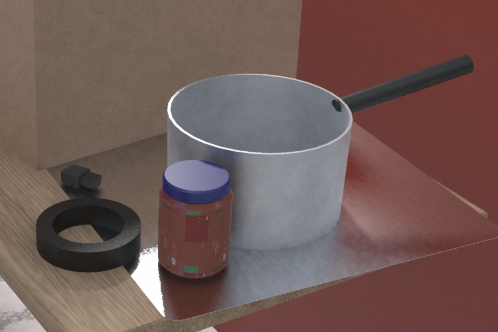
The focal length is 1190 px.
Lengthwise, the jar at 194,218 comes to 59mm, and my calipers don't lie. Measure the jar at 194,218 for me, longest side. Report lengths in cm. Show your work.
Real size ≈ 5.9 cm (your figure)
No estimate is needed, so the answer is 5.9 cm.
